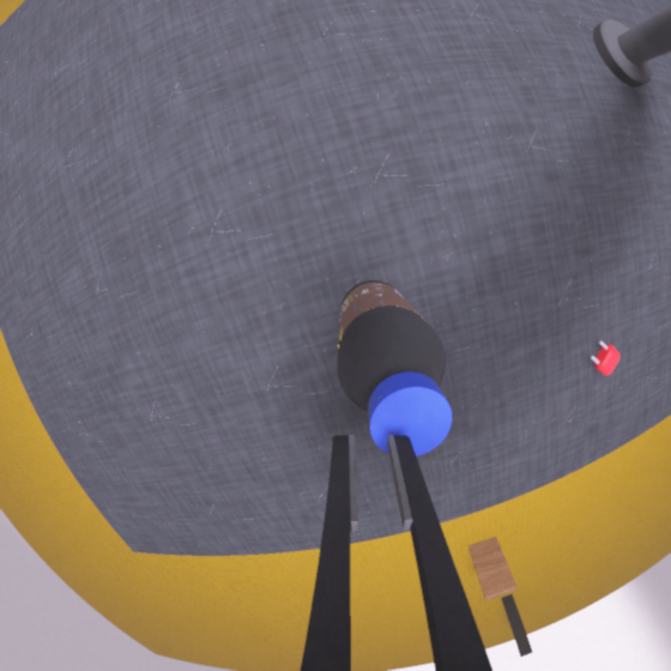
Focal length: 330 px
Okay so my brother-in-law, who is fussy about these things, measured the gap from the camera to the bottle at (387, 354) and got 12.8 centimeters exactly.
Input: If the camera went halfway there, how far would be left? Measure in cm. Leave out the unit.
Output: 6.4
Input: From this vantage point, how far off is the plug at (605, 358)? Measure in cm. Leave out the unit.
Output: 25.6
